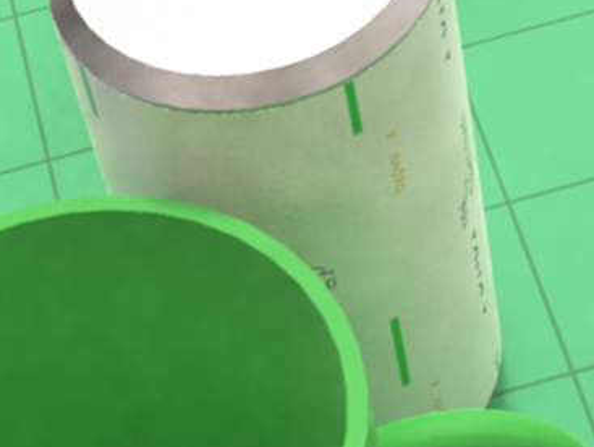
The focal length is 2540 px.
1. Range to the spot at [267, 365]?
The spot at [267, 365] is at a depth of 42.8 centimeters.
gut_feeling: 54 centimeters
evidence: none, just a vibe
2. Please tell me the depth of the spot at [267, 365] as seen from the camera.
The spot at [267, 365] is at a depth of 42.8 centimeters.
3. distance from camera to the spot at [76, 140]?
The range from the camera to the spot at [76, 140] is 55.6 centimeters.
